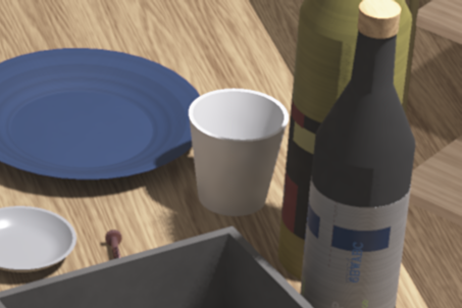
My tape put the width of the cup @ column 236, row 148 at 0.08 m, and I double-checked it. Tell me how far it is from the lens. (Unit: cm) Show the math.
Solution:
Physical size = 8.0 cm (from the question)
Opposite edges: (191, 140), (275, 162)
Size in pixels = sqrt((275 - 191)**2 + (162 - 140)**2) = 87 px
Focal length ~ 2470 px
Distance = focal length * physical size / size in pixels = 2470 * 8.0 / 87 = 227.1 cm
